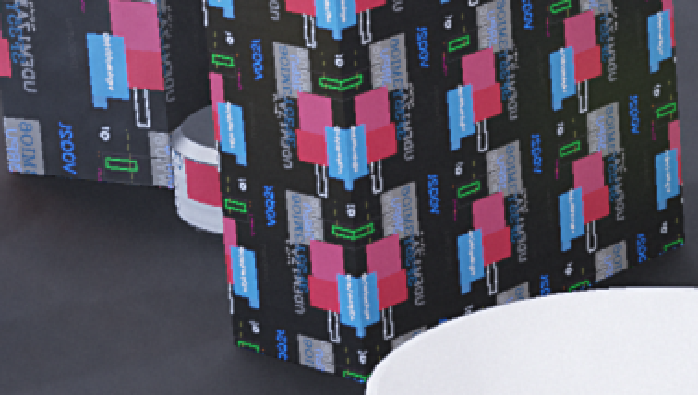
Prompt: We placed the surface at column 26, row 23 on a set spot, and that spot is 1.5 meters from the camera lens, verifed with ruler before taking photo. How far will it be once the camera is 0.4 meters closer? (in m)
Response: That comes to 1.1 meters.

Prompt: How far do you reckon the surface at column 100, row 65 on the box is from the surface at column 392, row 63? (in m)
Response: It comes to 0.25 meters.

